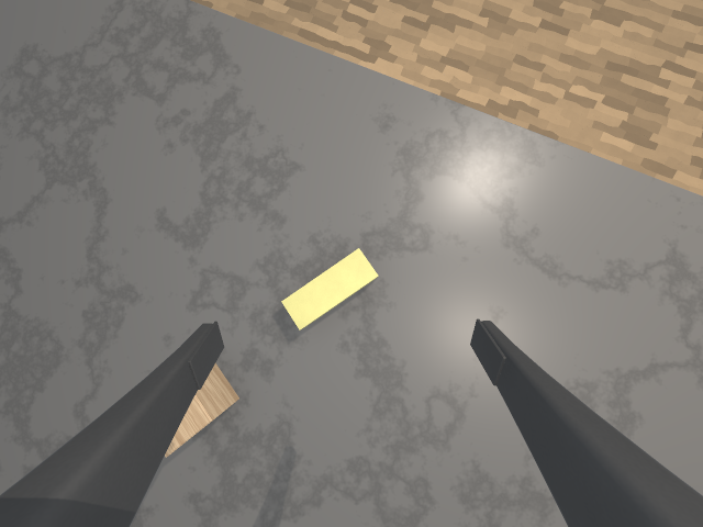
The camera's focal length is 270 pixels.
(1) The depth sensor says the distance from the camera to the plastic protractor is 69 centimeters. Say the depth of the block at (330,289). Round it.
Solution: The range from the camera to the block at (330,289) is 29 centimeters.
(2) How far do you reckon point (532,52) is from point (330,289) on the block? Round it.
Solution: The straight-line distance between point (330,289) on the block and point (532,52) is 163 centimeters.
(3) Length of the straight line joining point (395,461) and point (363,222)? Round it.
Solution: A straight line from point (395,461) to point (363,222) would be 27 centimeters long.
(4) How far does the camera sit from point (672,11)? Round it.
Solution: Seen from the camera, point (672,11) lies at a depth of 122 centimeters.
